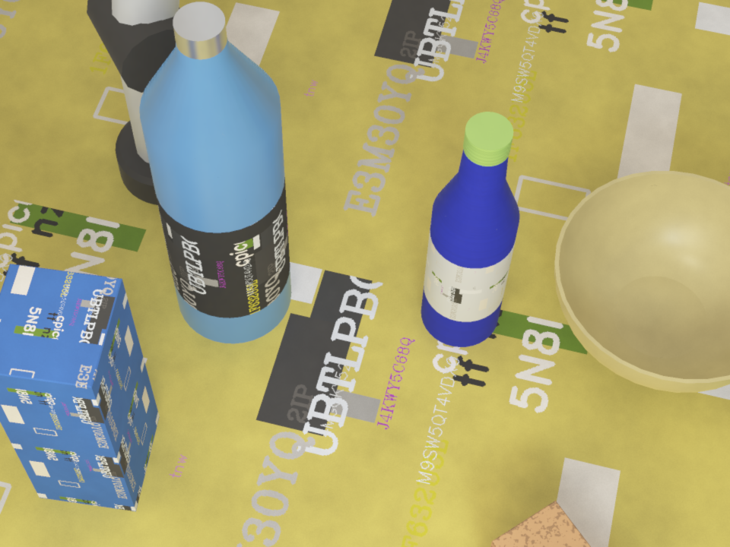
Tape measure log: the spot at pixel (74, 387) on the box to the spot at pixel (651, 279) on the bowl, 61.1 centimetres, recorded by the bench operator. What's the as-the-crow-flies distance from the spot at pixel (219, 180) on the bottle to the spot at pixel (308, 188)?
It comes to 33.4 centimetres.
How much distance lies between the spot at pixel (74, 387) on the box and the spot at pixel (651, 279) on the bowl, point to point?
That's given as 61.1 centimetres.
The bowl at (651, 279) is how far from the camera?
It's 131.8 centimetres away.
